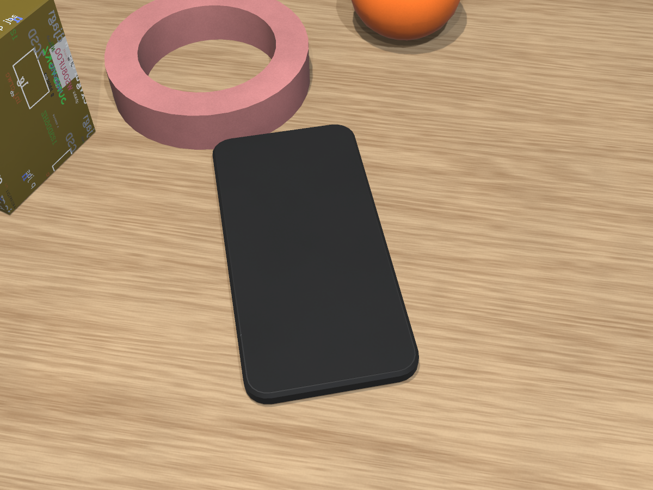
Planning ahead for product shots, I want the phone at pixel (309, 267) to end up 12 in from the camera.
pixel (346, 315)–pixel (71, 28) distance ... 11 in.
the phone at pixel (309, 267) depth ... 15 in.
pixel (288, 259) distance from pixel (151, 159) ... 4 in.
